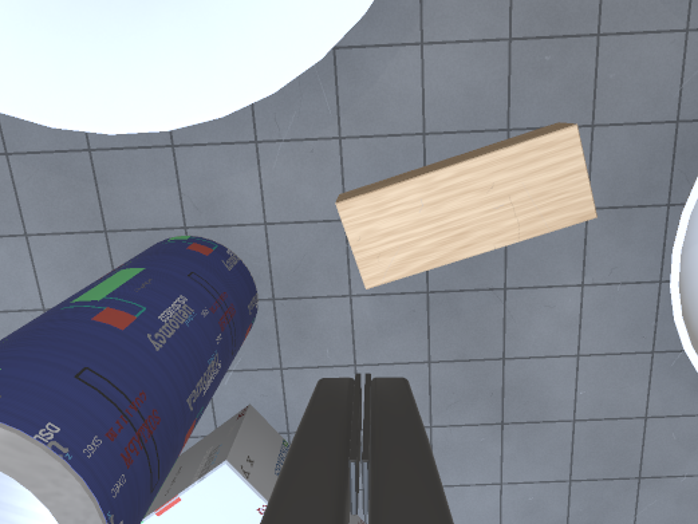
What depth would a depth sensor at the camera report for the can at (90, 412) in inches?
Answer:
About 4.2 inches.
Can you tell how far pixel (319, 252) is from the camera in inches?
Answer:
About 8.6 inches.
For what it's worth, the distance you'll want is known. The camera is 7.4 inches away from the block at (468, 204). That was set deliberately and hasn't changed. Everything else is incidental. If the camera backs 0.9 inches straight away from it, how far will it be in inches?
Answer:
8.3 inches.
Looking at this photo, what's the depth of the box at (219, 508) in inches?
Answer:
About 8.2 inches.
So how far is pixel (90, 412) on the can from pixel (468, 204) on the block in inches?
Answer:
About 5.3 inches.
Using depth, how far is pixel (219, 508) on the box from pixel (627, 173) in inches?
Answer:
About 8.1 inches.
